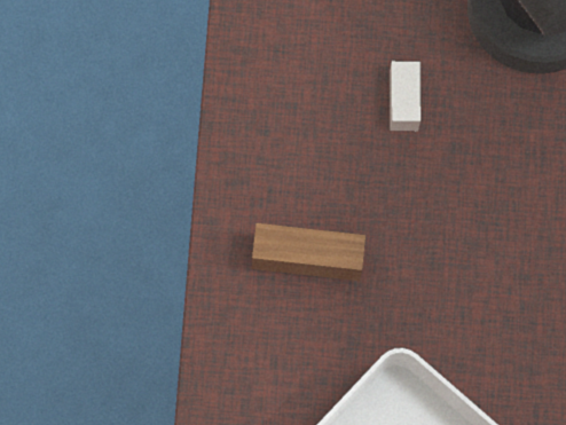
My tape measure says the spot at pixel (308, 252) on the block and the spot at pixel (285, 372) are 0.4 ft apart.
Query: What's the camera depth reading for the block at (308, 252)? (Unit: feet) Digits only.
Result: 8.3
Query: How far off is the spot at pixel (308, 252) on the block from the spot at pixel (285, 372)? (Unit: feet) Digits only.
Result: 0.4
